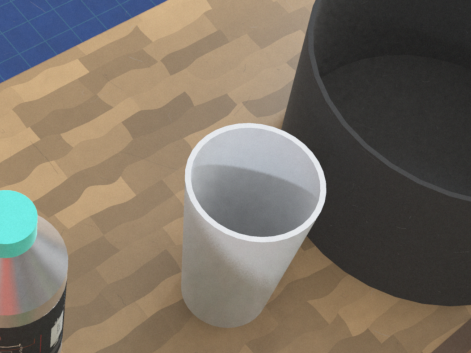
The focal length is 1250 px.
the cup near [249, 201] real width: 6.9 centimeters.
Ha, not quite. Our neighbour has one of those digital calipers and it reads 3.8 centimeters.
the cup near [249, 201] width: 3.8 centimeters.
